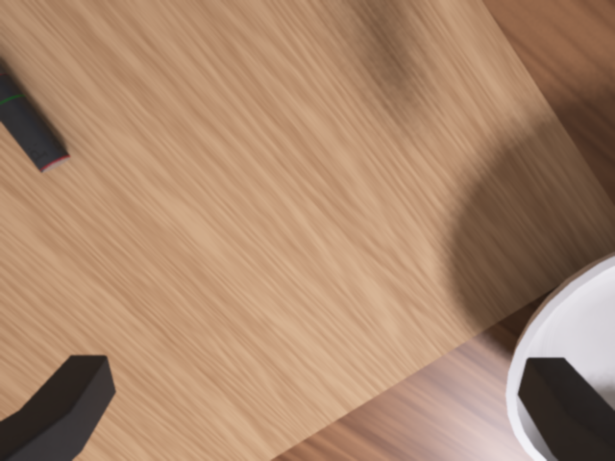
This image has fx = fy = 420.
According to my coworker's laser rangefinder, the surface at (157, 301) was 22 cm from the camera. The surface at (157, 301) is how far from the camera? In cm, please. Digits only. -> 22
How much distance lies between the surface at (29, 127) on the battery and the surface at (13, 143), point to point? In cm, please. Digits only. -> 2.4
